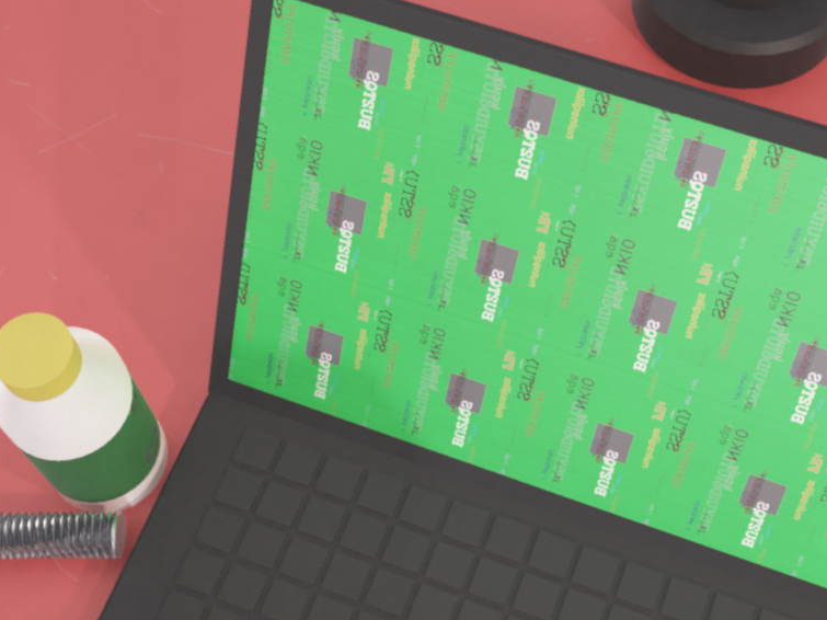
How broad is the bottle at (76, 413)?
The physical width of the bottle at (76, 413) comes out to 5cm.
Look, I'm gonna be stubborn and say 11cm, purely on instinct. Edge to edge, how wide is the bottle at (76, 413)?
The physical width of the bottle at (76, 413) comes out to 5cm.
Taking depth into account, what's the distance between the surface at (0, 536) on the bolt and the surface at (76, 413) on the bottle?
The Euclidean distance from the surface at (0, 536) on the bolt to the surface at (76, 413) on the bottle measures 9cm.
